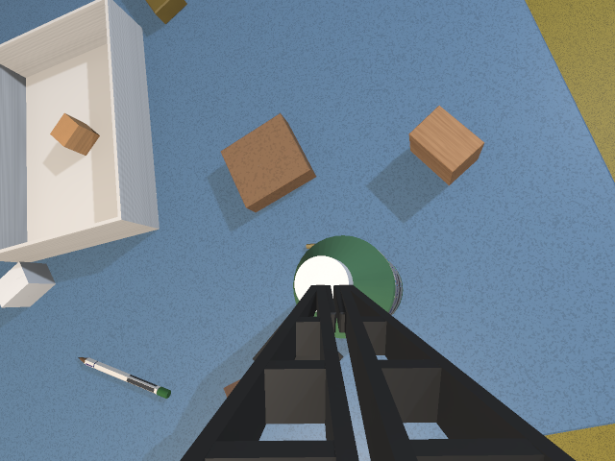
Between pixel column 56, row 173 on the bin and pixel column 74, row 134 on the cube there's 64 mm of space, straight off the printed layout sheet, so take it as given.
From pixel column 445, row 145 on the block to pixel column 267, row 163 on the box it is 146 mm.
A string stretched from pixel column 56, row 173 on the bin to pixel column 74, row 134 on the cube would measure 64 mm.
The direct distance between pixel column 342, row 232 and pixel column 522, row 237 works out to 137 mm.
